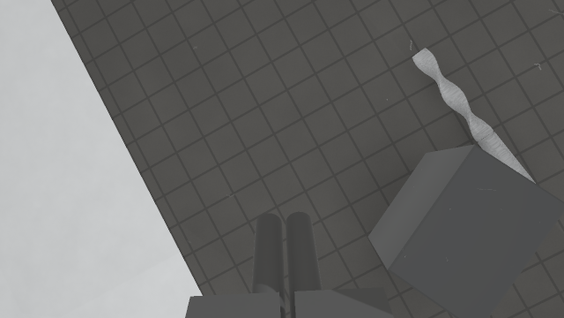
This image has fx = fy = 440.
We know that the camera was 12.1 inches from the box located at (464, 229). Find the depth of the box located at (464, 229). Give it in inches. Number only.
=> 12.1
